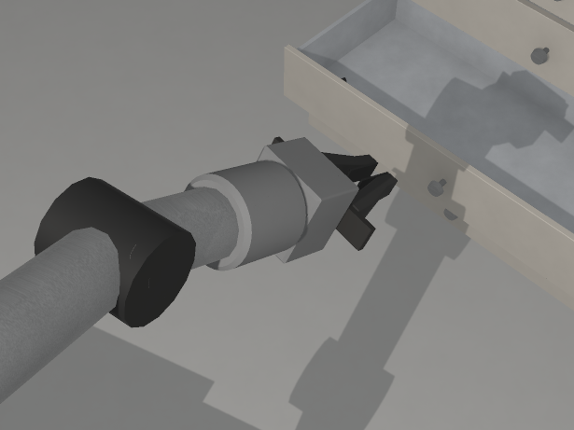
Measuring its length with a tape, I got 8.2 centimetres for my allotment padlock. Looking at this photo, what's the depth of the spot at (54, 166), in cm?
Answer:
About 201 centimetres.
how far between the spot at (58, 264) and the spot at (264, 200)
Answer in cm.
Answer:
About 14.2 centimetres.
